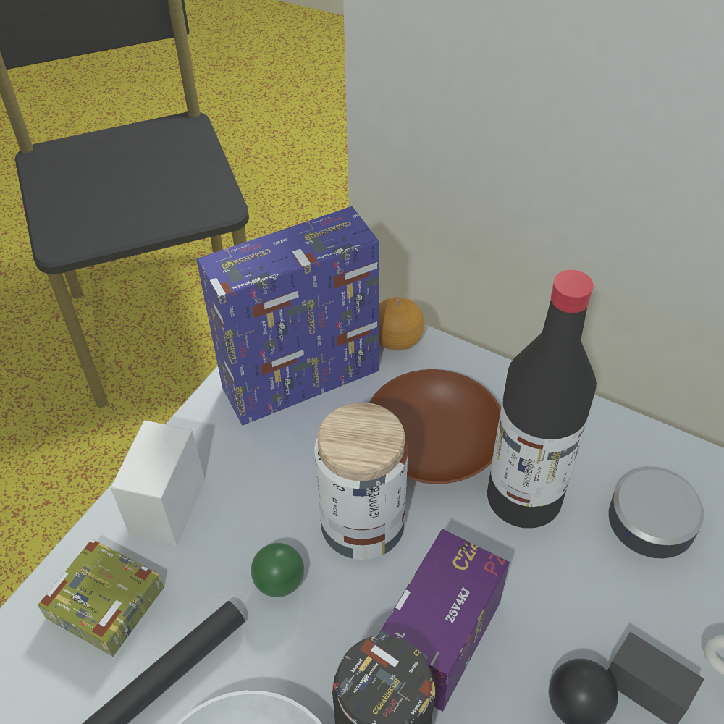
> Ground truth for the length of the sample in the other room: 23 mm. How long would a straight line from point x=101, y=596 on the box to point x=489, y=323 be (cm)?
62.9 cm
